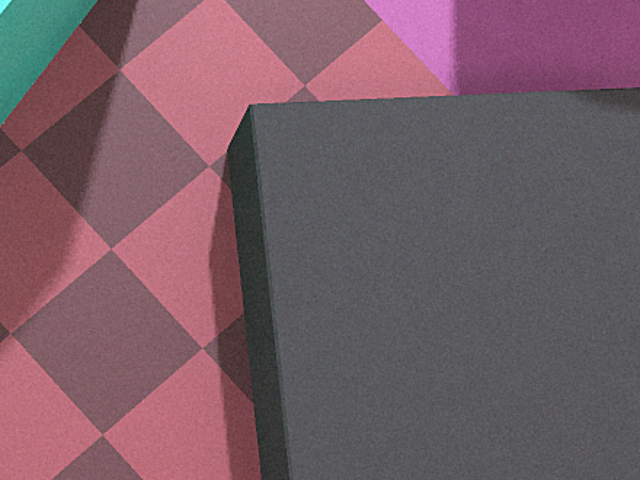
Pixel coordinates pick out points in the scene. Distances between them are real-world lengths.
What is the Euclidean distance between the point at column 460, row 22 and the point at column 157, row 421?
~5.6 inches

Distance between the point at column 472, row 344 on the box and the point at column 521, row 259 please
~1 inch

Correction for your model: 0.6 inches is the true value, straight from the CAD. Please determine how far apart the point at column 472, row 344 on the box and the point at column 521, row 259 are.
0.6 inches

